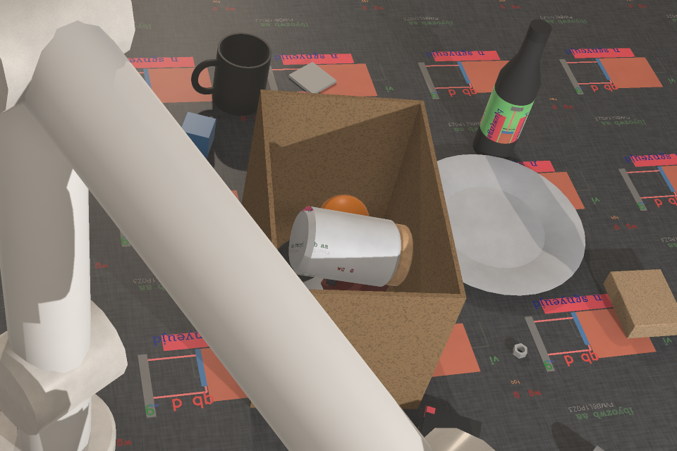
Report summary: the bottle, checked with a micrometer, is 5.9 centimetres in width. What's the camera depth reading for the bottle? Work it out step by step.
Actual span ≈ 5.9 cm (from the question)
Endpoints: (495, 81), (535, 97)
Span in pixels = √((535 - 495)² + (97 - 81)²) = 43 px
Focal length ≈ 1080 px
Distance = focal length · actual span / span in pixels = 1080 · 5.9 / 43 = 148.2 cm
